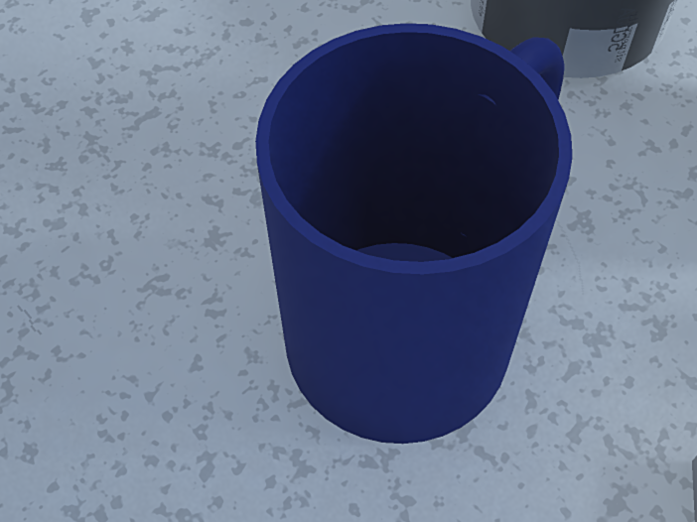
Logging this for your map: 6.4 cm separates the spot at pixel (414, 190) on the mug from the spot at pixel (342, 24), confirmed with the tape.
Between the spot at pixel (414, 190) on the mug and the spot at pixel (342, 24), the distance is 6.4 cm.
